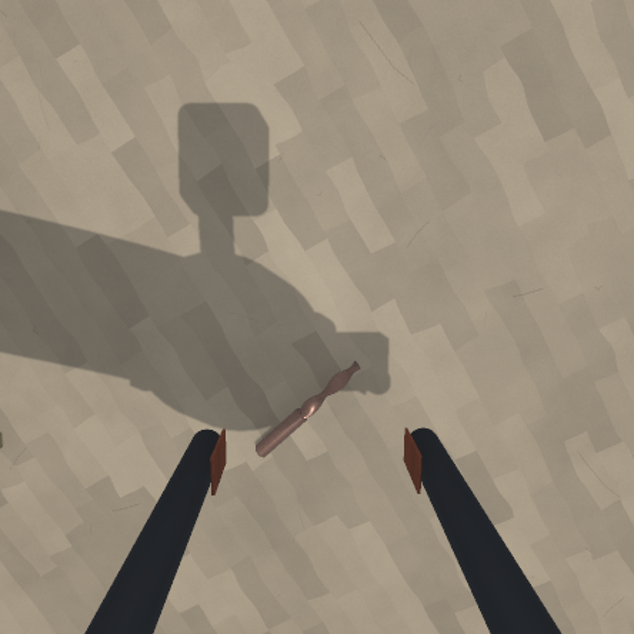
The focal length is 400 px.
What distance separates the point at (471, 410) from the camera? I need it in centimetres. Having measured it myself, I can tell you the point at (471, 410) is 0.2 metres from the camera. 20 cm.
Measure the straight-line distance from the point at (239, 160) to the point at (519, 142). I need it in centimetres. 12.2 cm.
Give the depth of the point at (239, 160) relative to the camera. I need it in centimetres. 17.3 cm.
